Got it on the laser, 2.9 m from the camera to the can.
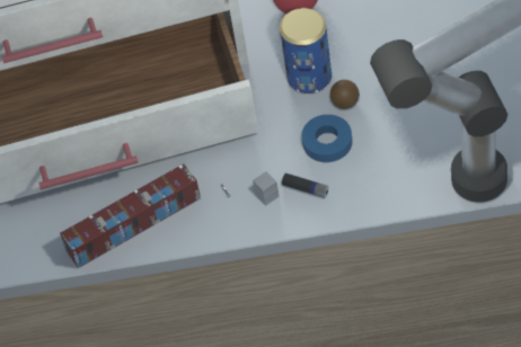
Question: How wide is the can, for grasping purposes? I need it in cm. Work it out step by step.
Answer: Depth ≈ 290.0 cm (from the question)
Endpoints: (283, 54), (328, 48)
Apparent size = √((328 − 283)² + (54 − 48)²) = 45 px
Focal length ≈ 2040 px
Real size = depth × apparent size ÷ focal length = 290.0 × 45 ÷ 2040 = 6.4 cm
